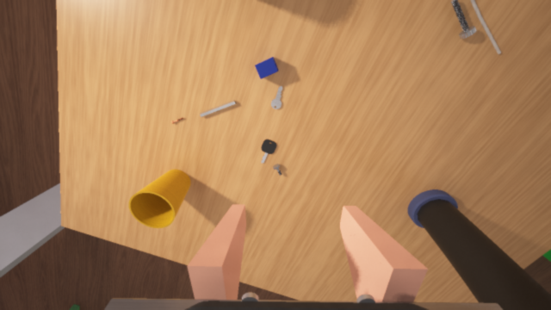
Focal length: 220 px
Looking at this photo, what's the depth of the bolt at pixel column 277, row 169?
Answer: 43.6cm
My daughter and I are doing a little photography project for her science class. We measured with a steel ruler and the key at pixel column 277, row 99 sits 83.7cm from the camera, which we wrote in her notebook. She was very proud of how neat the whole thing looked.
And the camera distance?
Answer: 83.7cm
